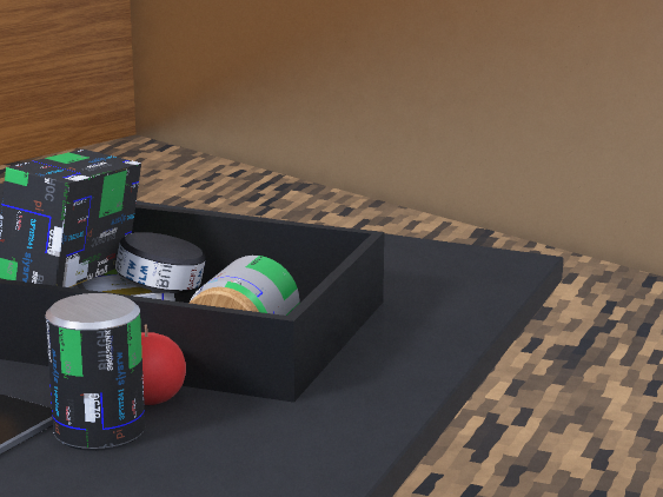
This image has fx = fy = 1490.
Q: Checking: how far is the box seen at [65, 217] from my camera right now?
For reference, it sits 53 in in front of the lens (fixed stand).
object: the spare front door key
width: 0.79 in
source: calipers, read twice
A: 53 in
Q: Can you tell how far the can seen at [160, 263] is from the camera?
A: 56 in
